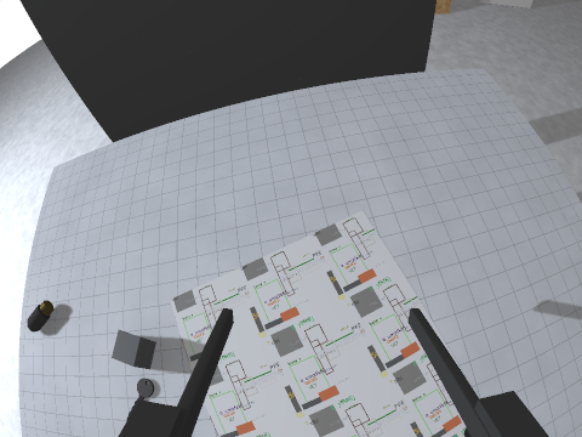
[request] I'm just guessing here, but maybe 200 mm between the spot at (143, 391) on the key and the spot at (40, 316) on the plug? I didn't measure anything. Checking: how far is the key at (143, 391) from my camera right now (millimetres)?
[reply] It's 243 mm away.
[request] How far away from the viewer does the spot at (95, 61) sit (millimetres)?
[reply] Somewhere near 479 mm.
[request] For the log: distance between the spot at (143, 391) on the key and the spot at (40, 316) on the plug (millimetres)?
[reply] It's about 169 mm.
